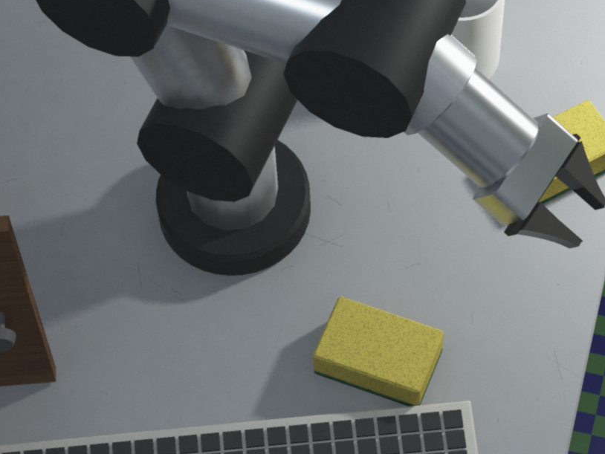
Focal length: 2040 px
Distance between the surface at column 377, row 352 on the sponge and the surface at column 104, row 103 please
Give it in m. 0.38
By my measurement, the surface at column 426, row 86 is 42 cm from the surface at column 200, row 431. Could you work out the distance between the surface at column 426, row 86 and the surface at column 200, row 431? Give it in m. 0.42
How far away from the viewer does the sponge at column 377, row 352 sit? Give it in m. 1.91
